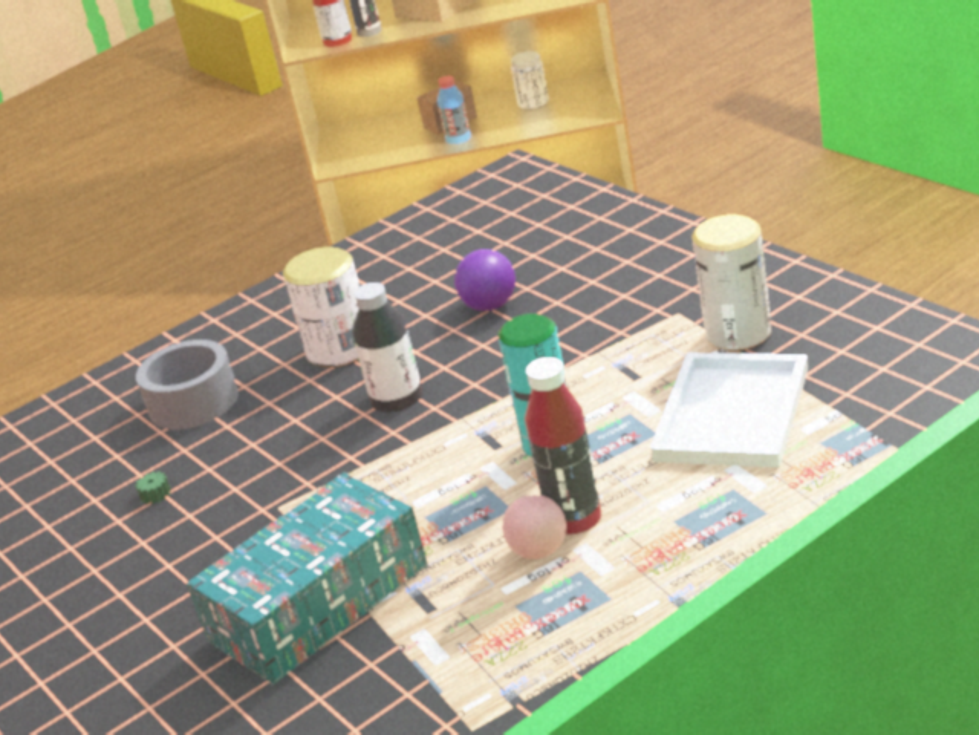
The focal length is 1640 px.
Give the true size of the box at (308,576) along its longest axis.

0.2 m

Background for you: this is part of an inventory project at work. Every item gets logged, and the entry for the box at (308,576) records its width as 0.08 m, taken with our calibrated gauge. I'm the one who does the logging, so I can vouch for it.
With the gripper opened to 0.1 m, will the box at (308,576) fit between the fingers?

Yes

